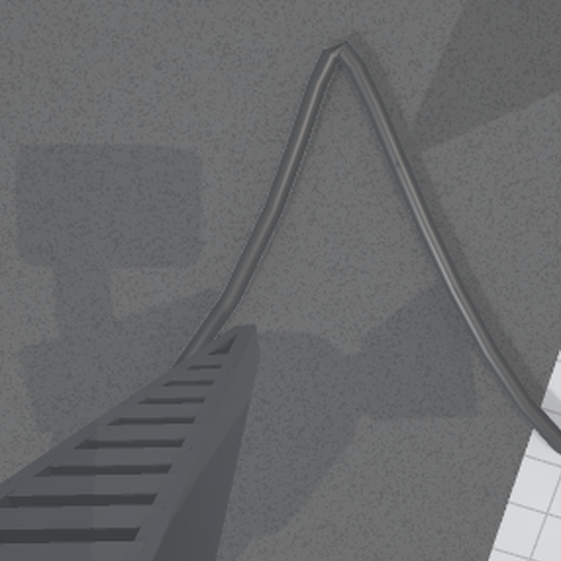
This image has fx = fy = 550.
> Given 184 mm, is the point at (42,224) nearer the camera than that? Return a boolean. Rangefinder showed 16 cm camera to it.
true
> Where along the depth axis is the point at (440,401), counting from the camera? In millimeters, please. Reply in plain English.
156 mm.
